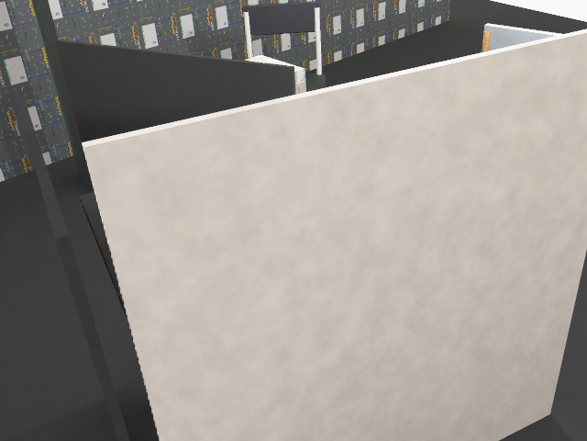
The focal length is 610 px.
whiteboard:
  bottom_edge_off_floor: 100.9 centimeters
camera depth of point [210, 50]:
425.2 centimeters
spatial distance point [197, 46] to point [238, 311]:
337.1 centimeters
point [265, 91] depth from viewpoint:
104.6 centimeters
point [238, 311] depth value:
113.5 centimeters
